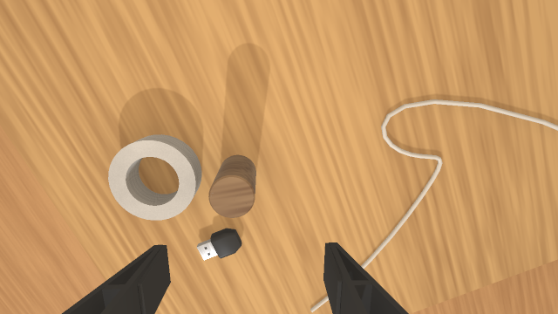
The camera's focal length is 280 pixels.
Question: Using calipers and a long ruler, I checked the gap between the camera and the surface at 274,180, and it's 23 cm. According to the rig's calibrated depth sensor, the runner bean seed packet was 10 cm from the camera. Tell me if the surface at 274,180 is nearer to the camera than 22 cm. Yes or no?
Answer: no

